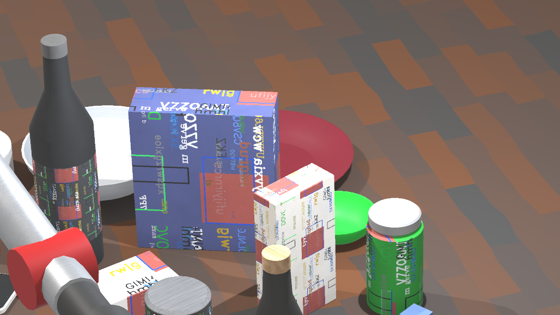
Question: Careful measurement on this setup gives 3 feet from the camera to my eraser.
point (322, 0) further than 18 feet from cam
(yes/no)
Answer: No

